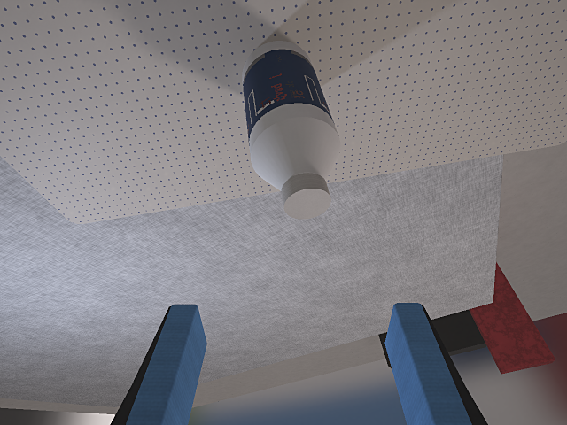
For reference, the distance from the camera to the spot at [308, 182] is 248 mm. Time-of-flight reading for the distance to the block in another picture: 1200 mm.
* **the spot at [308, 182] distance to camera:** 248 mm
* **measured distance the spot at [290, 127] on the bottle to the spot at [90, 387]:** 1475 mm
